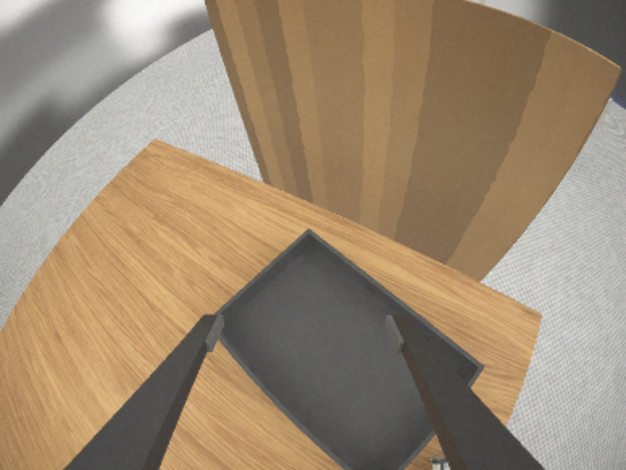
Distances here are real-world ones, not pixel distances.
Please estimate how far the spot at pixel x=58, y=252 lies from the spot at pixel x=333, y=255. Approximately 648 millimeters.
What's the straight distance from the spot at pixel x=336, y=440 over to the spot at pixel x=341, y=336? It's about 137 millimeters.
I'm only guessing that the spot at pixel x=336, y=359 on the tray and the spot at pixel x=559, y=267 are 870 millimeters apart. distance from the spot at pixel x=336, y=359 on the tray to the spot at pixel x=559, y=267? ~1582 millimeters
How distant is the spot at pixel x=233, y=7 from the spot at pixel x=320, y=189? They're about 677 millimeters apart.
